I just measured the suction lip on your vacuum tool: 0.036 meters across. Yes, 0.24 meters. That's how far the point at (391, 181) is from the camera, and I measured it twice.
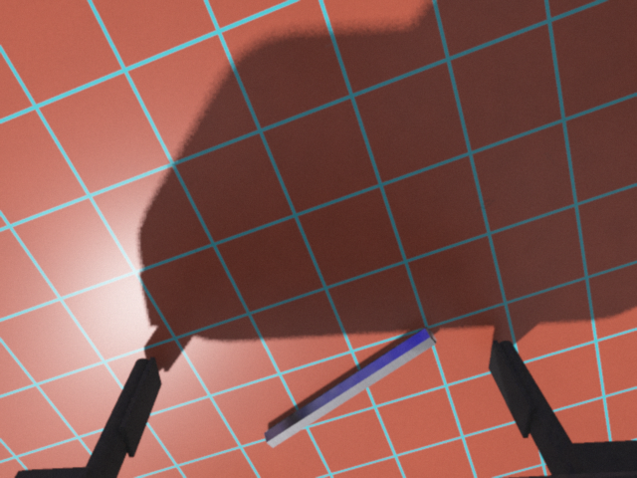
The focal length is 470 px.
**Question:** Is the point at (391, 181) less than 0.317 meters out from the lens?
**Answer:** Yes.

